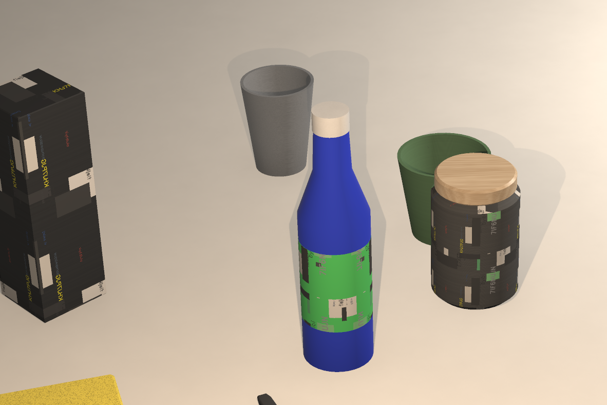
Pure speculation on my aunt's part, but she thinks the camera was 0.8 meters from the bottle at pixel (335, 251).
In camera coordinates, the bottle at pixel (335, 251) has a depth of 1.44 meters.
